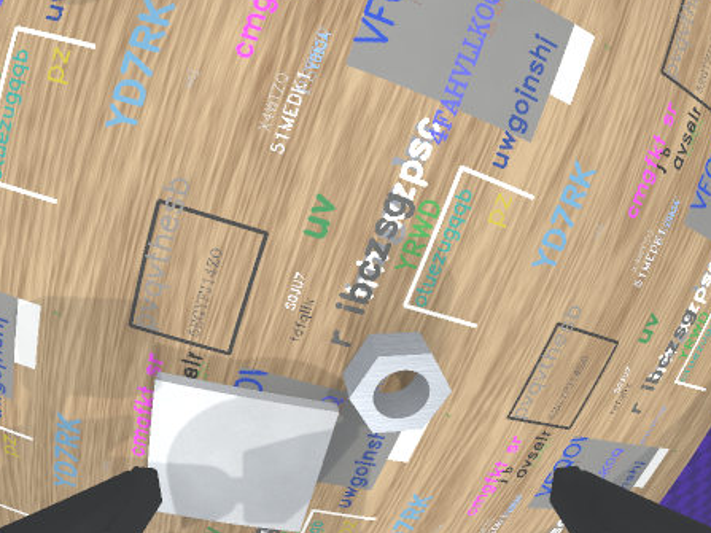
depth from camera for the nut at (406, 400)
18.7 centimetres.
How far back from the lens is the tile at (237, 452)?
18.6 centimetres.
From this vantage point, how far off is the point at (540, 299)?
19.1 centimetres.
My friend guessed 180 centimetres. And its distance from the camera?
19.1 centimetres.
